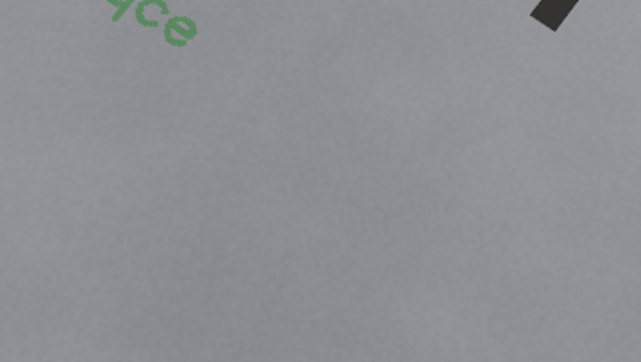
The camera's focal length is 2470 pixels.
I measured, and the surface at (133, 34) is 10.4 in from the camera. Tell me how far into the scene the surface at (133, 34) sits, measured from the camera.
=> 10.4 in.
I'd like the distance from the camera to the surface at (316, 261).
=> 10.1 in.
